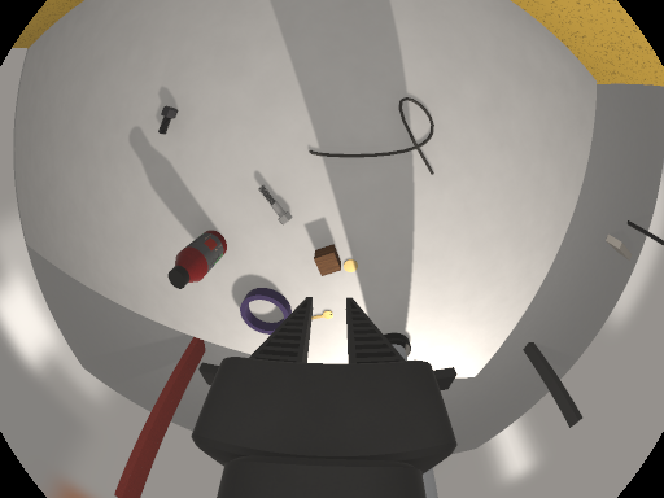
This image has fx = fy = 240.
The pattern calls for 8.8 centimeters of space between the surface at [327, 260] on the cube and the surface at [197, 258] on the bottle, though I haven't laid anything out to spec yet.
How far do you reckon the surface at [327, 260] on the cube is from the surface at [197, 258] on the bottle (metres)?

0.19

